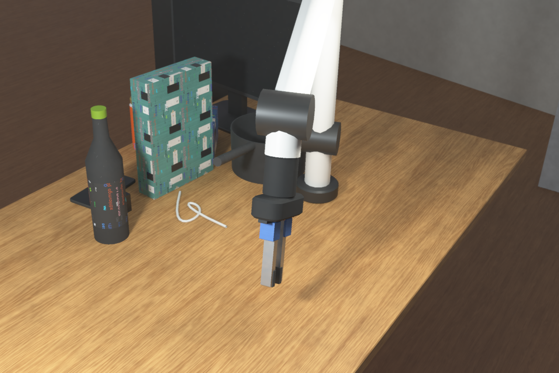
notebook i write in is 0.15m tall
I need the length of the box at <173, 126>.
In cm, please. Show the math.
Distance from the camera ≈ 165.7 cm
Edge pixels: (170, 65), (179, 186)
Size in the image = √((179 − 170)² + (186 − 65)²) = 121 px
Focal length ≈ 690 px
Real size = distance from the camera × size in the image / focal length = 165.7 × 121 / 690 = 29.1 cm
